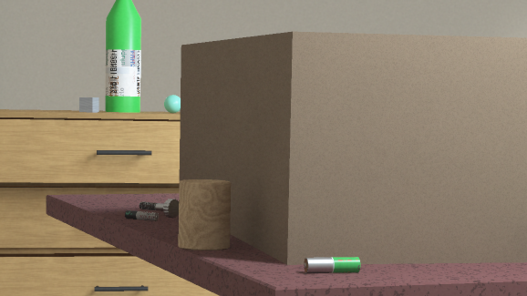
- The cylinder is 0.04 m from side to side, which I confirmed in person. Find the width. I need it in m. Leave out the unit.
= 0.04
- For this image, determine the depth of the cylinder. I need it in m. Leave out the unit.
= 1.08
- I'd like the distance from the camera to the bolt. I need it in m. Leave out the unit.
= 1.32
